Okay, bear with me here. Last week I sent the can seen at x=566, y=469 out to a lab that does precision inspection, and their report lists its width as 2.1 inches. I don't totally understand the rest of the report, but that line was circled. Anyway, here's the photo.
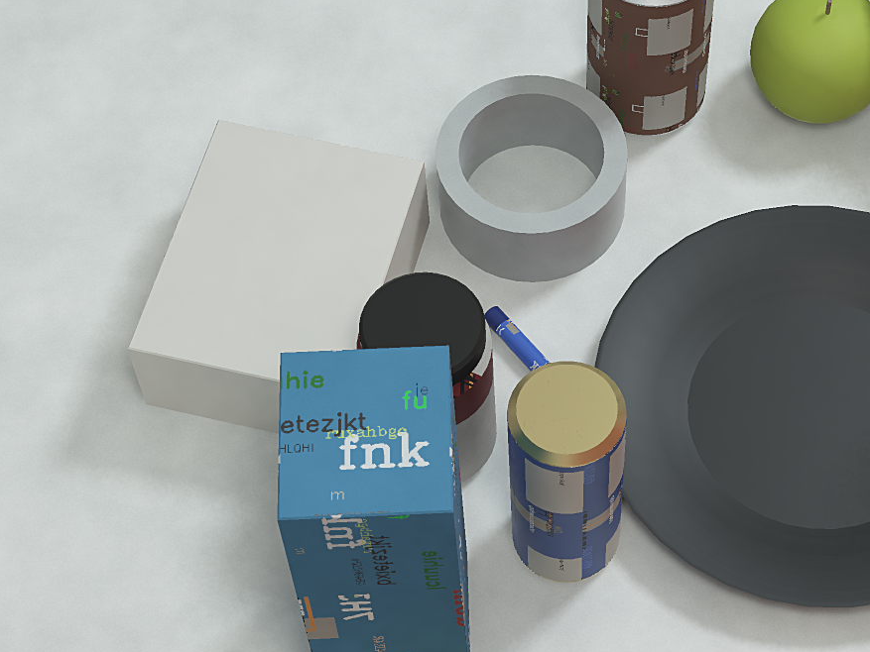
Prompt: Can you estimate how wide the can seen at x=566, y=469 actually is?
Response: 2.1 inches wide.

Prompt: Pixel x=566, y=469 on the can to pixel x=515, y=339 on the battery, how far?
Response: 7.4 inches

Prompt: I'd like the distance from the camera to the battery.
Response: 46.6 inches from the camera.

